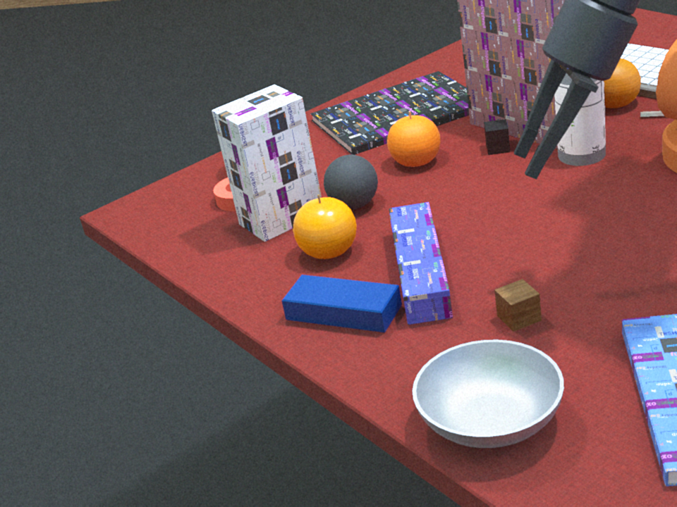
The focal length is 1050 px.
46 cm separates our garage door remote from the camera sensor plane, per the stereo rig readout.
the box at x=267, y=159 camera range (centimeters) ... 121
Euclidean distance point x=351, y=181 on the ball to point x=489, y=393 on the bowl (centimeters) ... 38
